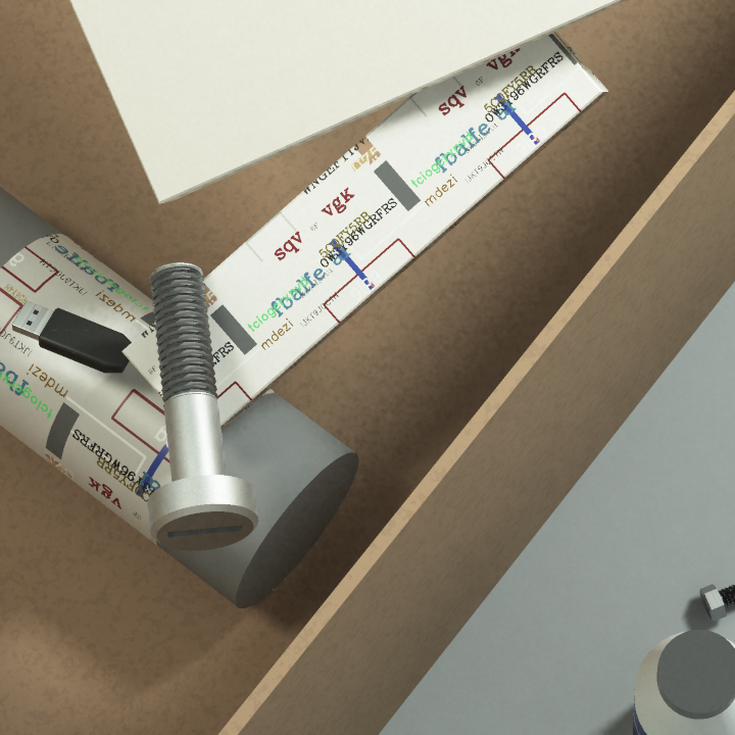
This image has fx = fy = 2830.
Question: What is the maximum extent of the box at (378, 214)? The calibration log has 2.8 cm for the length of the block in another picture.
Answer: 17.4 cm

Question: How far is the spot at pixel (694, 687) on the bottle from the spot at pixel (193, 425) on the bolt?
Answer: 20 cm

